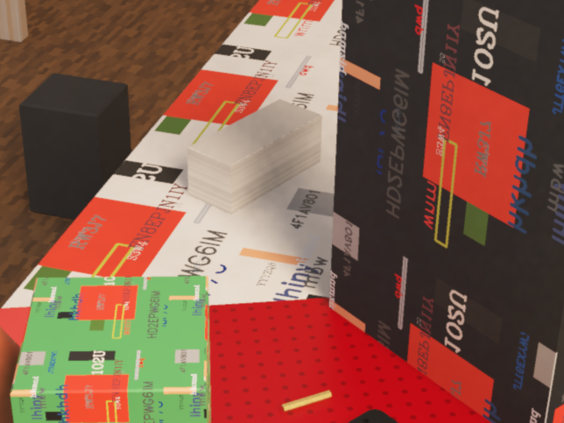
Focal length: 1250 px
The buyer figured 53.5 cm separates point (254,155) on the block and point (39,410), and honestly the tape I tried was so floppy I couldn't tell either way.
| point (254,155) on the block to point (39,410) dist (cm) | 48.8 |
